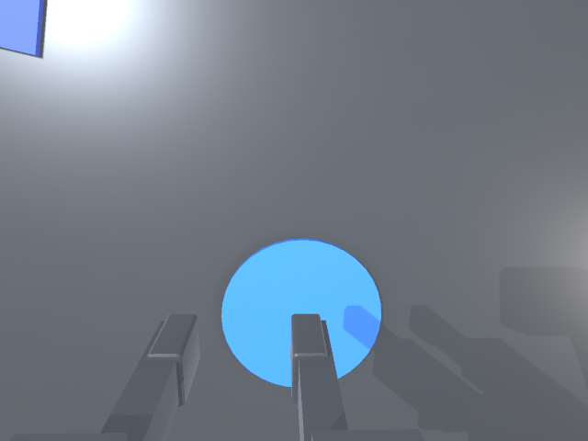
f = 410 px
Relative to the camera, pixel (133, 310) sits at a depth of 24.3 centimeters.
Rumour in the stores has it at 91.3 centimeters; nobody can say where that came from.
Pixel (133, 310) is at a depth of 24.3 centimeters.
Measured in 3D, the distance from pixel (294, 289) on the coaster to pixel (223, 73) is 12.6 centimeters.
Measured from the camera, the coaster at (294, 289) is 23.9 centimeters away.
